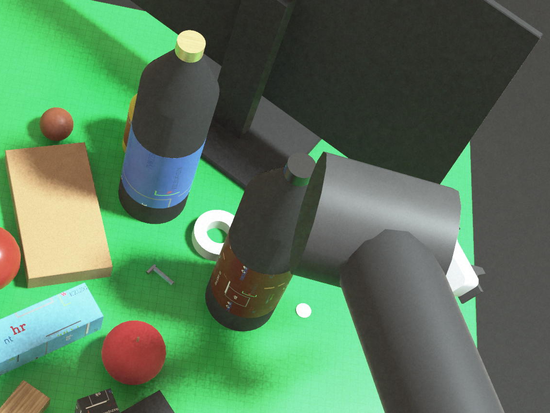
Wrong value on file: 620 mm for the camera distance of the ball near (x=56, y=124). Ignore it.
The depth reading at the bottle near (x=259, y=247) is 1125 mm.
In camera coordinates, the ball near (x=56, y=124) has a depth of 1340 mm.
